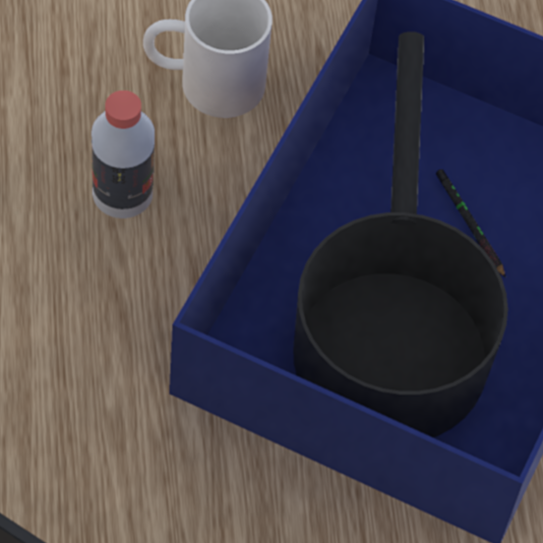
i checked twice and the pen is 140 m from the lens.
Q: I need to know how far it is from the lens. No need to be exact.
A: That 140 m doesn't fit this picture. I'd estimate 2 m.
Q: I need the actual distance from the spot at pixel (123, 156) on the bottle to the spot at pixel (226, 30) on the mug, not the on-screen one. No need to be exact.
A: It's about 0.2 m.
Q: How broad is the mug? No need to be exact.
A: Maybe 0.1 m.
